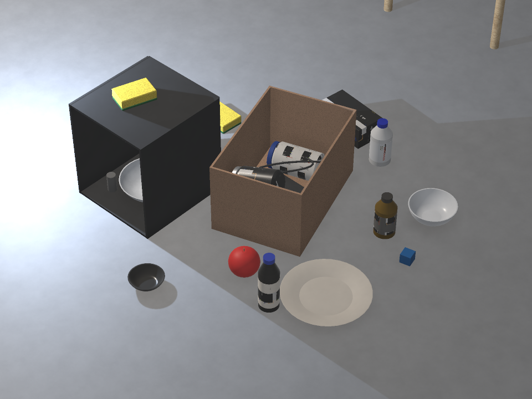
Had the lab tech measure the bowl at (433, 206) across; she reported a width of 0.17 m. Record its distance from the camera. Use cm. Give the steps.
Real span = 17.0 cm (from the question)
Edges: (409, 207), (457, 207)
Apparent span = 457 - 409 = 48 px
Focal length ≈ 1380 px
Distance = focal length × real span / apparent span = 1380 × 17.0 / 48 = 488.8 cm
